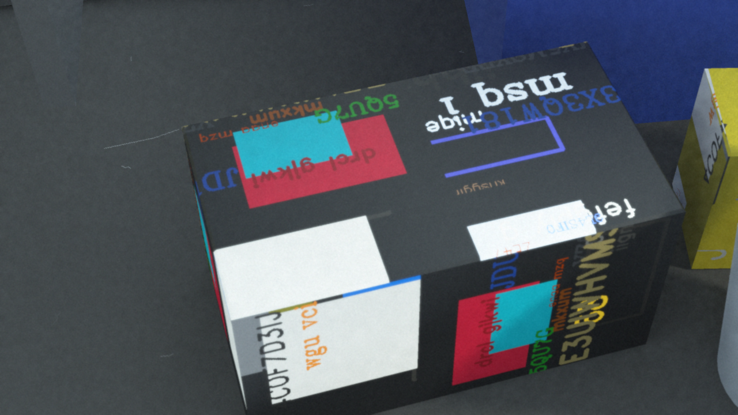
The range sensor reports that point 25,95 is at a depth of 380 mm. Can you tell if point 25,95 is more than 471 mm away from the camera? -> No.
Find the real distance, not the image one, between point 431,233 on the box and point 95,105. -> ~149 mm.
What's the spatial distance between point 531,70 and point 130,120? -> ~133 mm.
